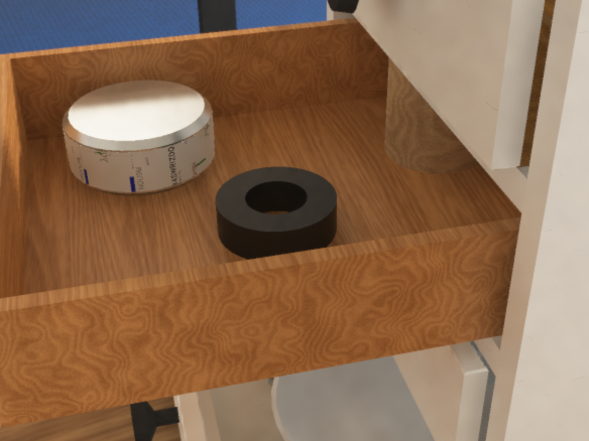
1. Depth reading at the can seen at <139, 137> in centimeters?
46.3 cm
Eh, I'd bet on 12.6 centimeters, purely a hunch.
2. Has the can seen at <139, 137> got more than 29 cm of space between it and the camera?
yes
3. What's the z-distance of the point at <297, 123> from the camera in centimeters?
54.9 cm
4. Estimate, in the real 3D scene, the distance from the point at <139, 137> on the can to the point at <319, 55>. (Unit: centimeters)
14.6 cm
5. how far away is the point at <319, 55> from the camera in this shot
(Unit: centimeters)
55.2 cm
